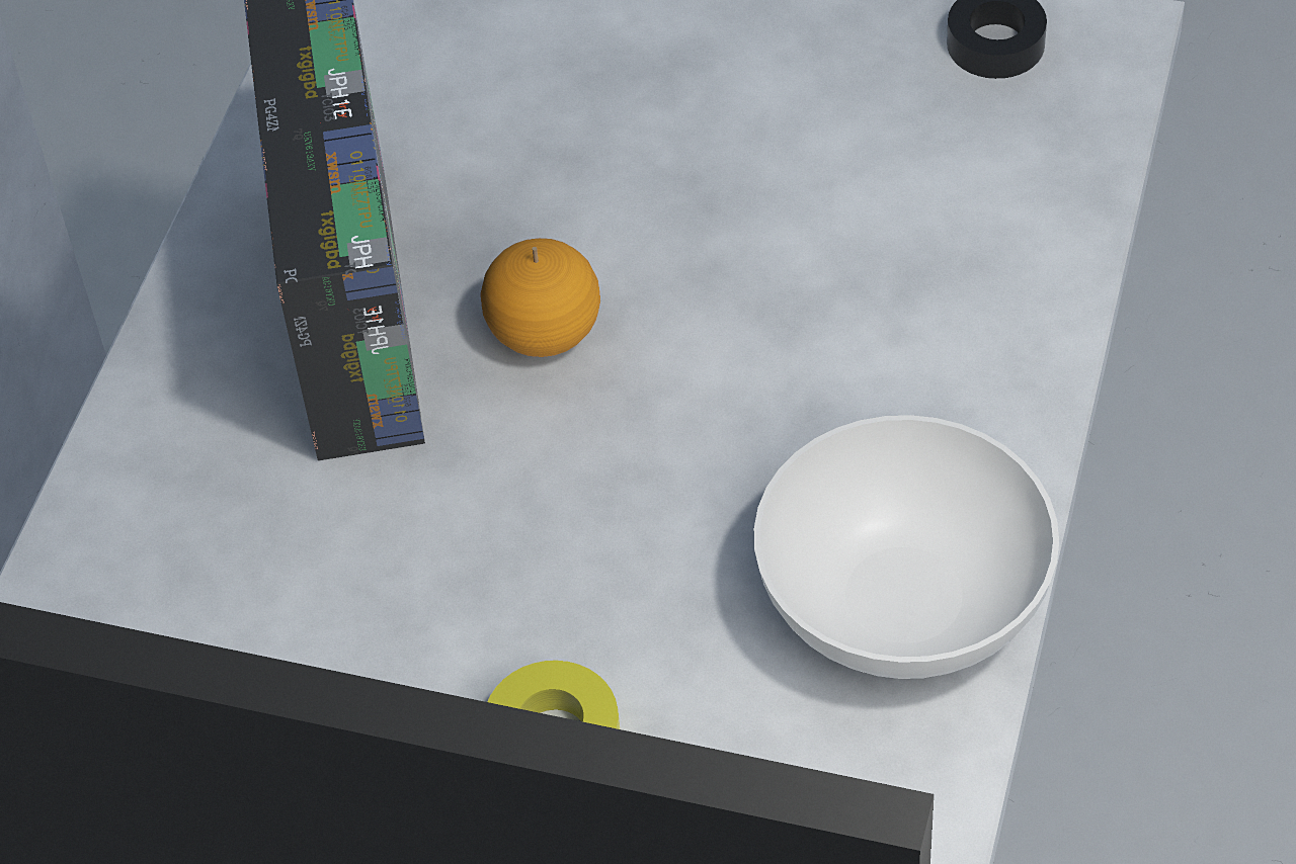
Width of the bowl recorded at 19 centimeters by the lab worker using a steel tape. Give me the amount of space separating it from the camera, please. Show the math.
Actual size ~ 19.0 cm (as stated)
Opposite edges: (754, 546), (1058, 546)
Size in the image = 1058 - 754 = 304 px
Focal length ~ 2900 px
Distance = focal length * actual size / size in the image = 2900 * 19.0 / 304 = 181.2 cm
